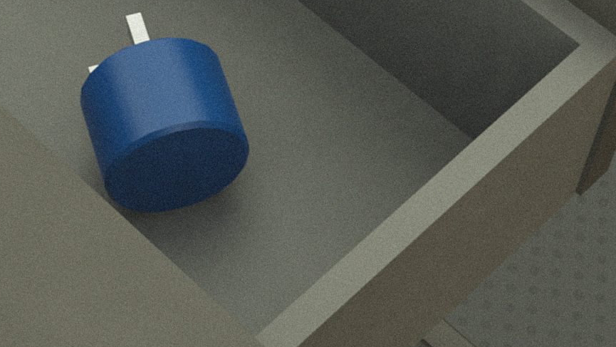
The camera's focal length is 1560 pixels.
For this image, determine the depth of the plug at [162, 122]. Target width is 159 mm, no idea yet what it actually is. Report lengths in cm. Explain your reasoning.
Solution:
Physical span ~ 3.9 cm
Edges: (88, 131), (229, 89)
Span in pixels = sqrt((229 - 88)**2 + (131 - 89)**2) = 147 px
Distance from the camera = focal length * physical span / span in pixels = 1560 * 3.9 / 147 = 41.4 cm
